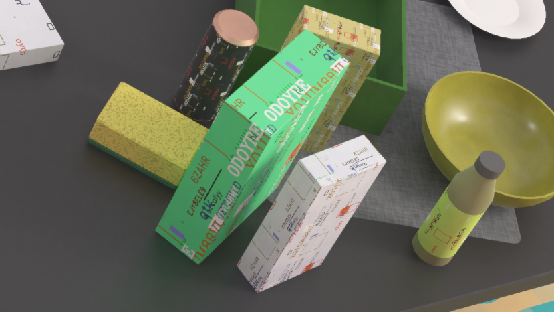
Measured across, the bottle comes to 5 centimetres.
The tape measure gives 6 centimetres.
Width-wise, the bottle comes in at 6 centimetres.
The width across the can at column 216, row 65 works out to 7 centimetres.
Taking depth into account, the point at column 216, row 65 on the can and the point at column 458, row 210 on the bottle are 38 centimetres apart.
